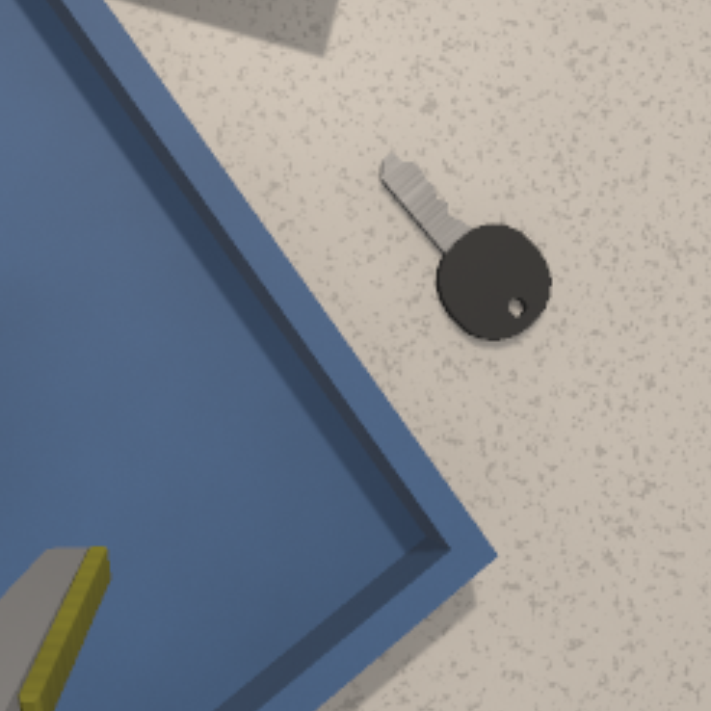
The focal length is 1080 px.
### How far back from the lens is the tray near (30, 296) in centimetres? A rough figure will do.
around 21 centimeters

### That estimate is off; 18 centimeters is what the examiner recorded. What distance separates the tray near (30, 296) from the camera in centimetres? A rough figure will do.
18 centimeters

